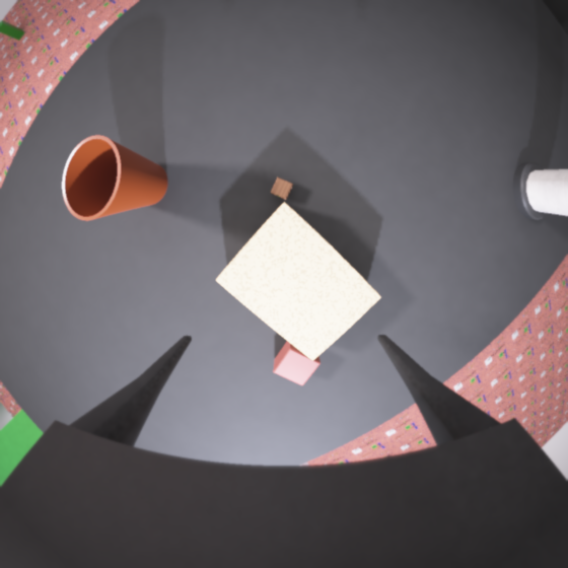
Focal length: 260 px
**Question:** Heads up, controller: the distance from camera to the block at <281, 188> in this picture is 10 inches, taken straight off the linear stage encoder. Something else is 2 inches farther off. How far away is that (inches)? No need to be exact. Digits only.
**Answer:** 12

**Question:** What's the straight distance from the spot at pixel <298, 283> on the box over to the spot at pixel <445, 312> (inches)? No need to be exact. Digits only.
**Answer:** 9

